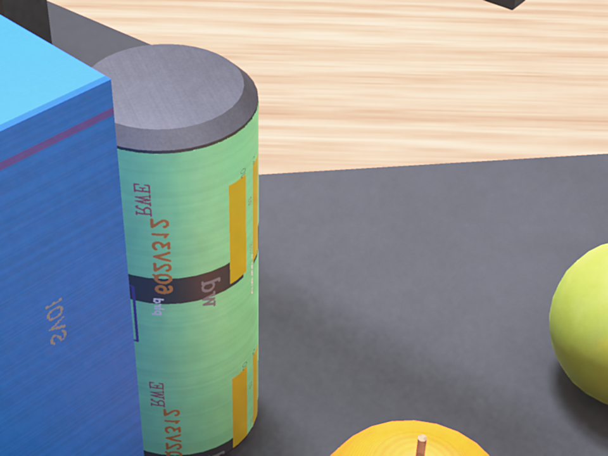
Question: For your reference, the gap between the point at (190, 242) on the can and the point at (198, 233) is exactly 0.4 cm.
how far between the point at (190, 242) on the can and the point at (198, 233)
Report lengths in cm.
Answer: 0.4 cm

